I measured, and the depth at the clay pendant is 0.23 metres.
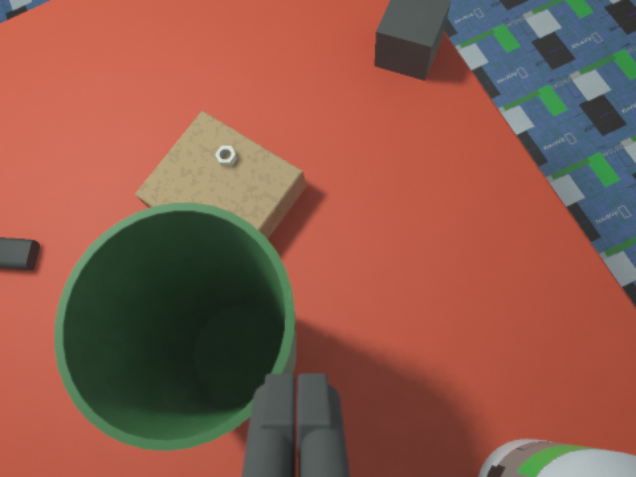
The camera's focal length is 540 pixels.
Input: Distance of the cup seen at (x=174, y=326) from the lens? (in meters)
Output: 0.252 metres
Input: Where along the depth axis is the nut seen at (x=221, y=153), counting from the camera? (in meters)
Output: 0.288 metres
